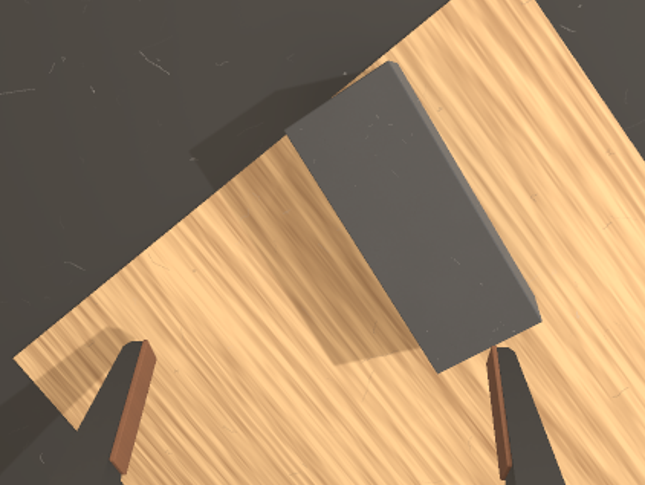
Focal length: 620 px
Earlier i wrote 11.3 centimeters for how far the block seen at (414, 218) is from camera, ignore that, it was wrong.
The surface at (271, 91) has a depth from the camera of 21.7 centimeters.
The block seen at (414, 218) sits 18.9 centimeters from the camera.
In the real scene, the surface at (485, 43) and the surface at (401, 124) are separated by 4.3 centimeters, point to point.
